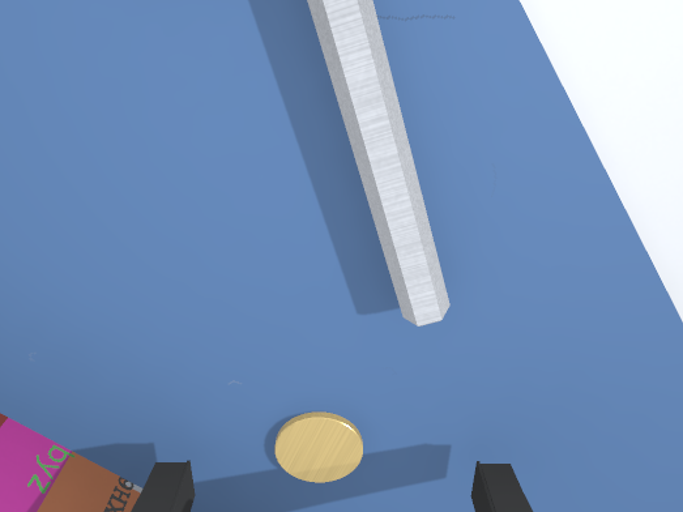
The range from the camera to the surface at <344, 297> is 10cm.
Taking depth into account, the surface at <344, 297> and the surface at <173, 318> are 3cm apart.
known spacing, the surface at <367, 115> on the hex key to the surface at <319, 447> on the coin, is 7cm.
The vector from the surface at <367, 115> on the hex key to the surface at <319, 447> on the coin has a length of 7cm.
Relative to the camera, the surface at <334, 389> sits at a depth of 11cm.
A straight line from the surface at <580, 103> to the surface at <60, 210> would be 9cm long.
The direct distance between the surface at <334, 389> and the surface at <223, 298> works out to 3cm.
